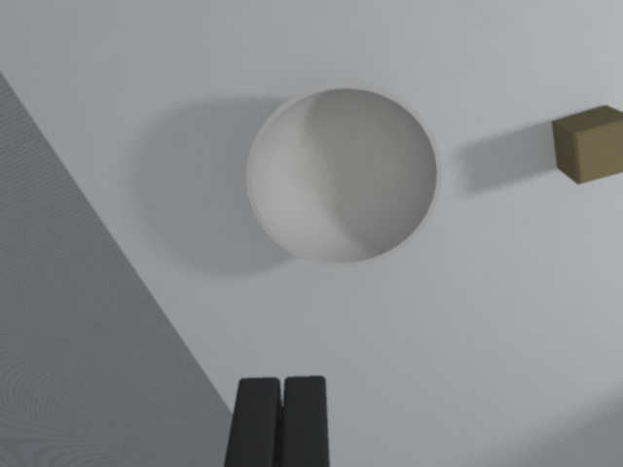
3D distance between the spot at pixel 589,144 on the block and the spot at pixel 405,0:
5 inches
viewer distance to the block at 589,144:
10.6 inches
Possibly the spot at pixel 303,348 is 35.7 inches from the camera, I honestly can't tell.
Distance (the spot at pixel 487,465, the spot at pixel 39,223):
43 inches
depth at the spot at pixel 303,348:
14.7 inches
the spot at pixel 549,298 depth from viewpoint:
13.8 inches
